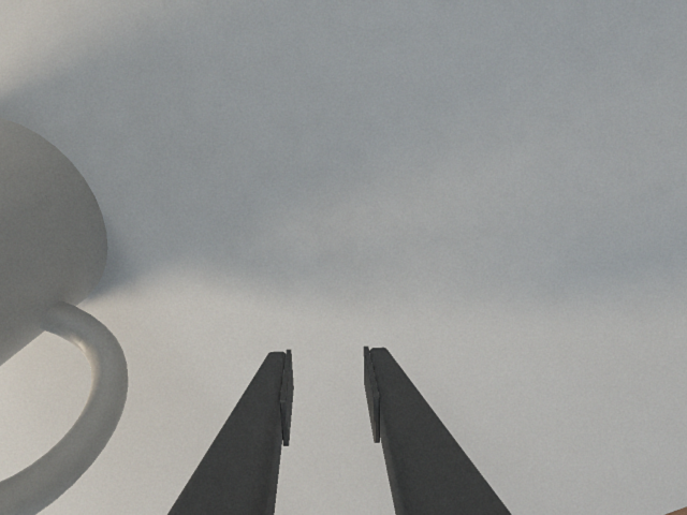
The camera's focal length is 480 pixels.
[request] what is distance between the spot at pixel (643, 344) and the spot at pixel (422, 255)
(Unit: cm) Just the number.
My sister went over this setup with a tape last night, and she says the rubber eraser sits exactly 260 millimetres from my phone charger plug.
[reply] 7.2
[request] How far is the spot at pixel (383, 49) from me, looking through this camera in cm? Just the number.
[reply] 12.5
